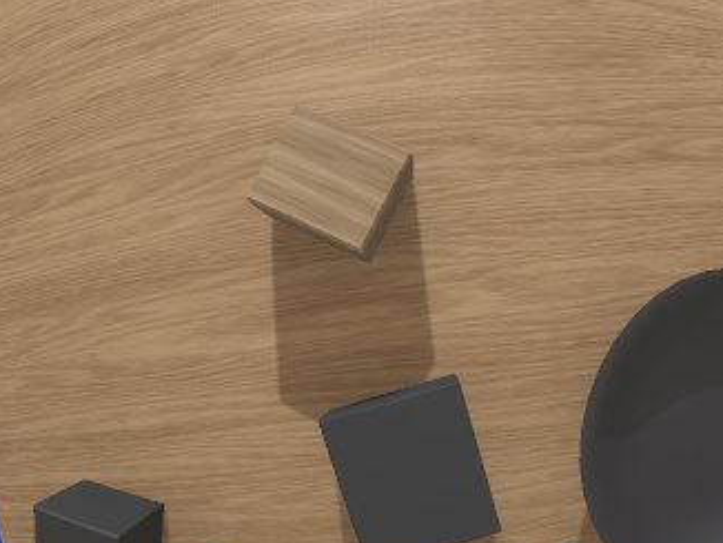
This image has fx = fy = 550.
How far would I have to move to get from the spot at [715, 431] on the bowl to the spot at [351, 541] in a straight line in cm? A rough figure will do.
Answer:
19 cm
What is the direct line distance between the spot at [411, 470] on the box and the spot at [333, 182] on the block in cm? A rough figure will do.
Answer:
12 cm
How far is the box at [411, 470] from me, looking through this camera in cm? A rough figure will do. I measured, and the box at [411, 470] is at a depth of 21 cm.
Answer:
21 cm
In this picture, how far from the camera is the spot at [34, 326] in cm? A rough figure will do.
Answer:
27 cm
